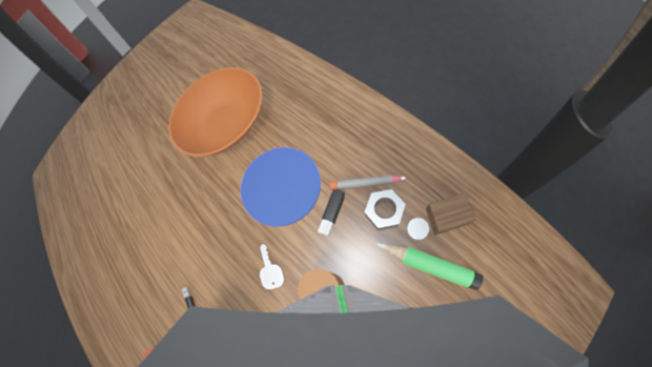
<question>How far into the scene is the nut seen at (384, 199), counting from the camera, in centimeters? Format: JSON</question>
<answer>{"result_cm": 31.2}</answer>
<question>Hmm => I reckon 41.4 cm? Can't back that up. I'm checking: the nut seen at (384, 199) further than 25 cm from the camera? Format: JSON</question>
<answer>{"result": true}</answer>
